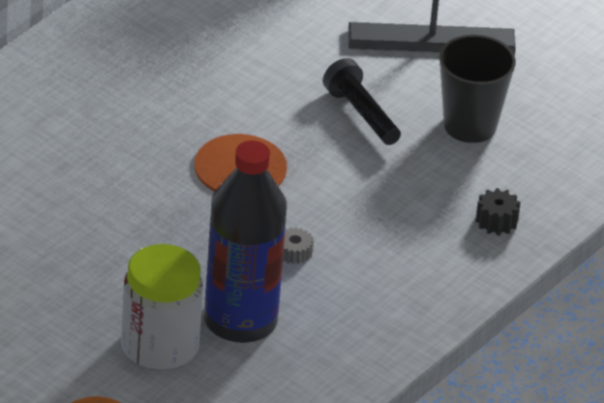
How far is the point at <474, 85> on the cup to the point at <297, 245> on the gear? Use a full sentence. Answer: Measured point to point, the point at <474, 85> on the cup and the point at <297, 245> on the gear are 0.24 metres apart.
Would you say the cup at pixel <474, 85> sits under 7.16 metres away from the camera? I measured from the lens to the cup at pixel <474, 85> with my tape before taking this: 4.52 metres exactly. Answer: Yes.
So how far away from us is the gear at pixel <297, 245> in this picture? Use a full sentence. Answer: The z-distance from the camera to the gear at pixel <297, 245> is 4.44 metres.
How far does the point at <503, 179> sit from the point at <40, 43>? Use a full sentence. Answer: The direct distance between the point at <40, 43> and the point at <503, 179> works out to 0.47 metres.
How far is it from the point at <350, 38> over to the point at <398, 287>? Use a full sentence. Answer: The 3D distance between the point at <350, 38> and the point at <398, 287> comes to 0.34 metres.
